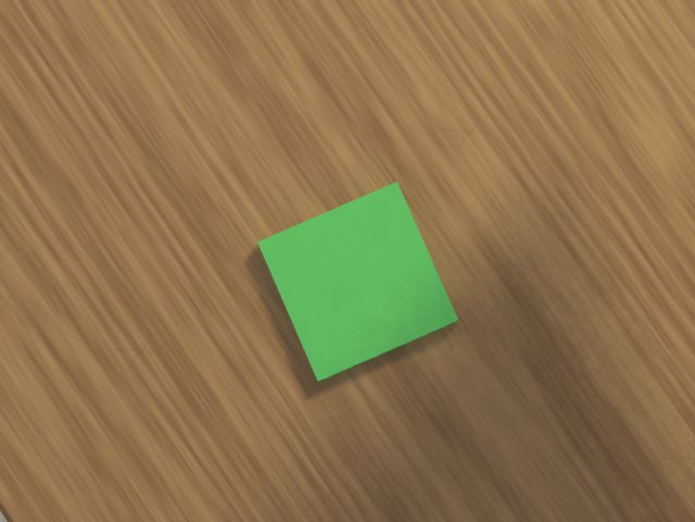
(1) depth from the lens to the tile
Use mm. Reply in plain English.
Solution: Depth: 1068 millimeters.
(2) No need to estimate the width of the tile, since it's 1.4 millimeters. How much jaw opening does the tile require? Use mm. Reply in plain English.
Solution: Roughly 61 millimeters. The 1.4 millimeters figure must have the wrong number or unit.
